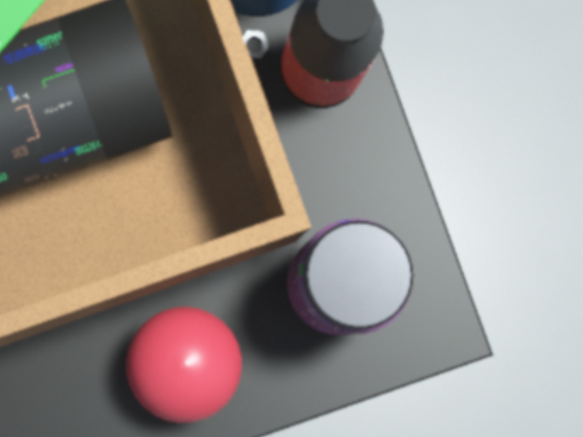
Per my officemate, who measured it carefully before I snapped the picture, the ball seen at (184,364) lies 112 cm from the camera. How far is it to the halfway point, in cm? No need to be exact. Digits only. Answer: 56
